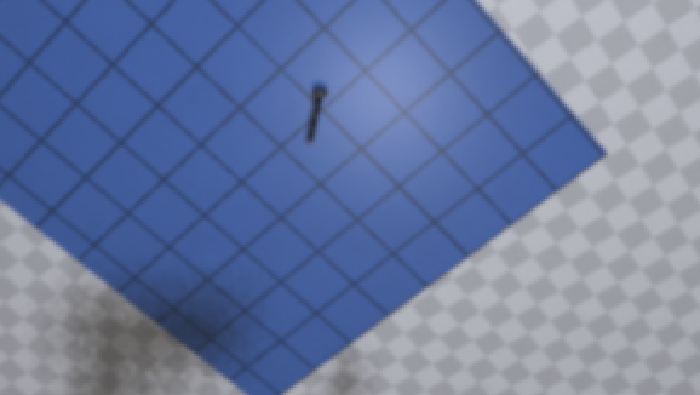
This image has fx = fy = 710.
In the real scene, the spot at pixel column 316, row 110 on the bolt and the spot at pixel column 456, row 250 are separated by 4.5 in, point to point.
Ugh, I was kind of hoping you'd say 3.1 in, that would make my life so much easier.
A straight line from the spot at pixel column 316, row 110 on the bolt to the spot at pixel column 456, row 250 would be 4.5 in long.
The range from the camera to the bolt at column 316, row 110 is 13.8 in.
